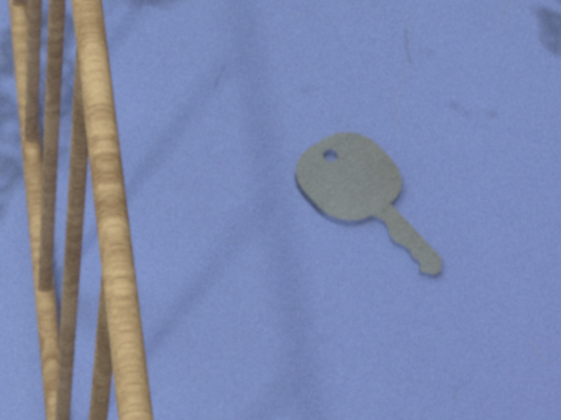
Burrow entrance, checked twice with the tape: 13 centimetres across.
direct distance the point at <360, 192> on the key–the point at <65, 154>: 8 centimetres
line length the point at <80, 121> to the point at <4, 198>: 16 centimetres
